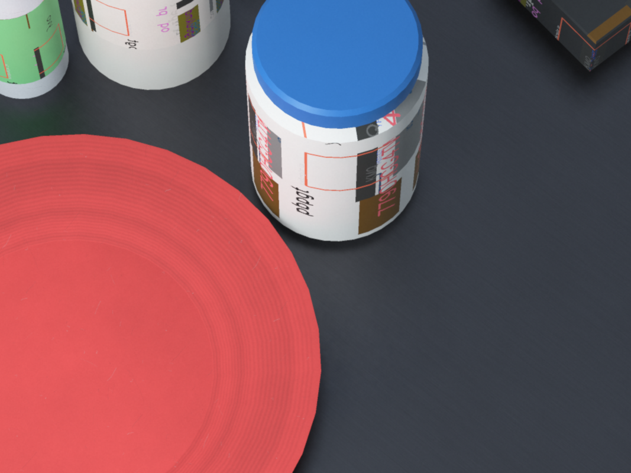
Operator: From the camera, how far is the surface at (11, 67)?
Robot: 107.3 cm
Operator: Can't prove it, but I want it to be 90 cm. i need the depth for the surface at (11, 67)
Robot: 107.3 cm
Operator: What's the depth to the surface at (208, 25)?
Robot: 107.4 cm
